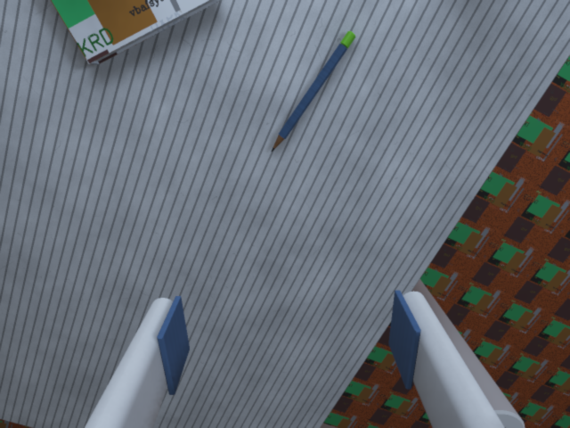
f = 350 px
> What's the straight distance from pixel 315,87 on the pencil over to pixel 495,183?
1085 mm
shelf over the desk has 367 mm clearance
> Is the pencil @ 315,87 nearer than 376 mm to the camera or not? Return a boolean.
true
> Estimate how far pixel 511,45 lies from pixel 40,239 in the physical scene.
489 mm
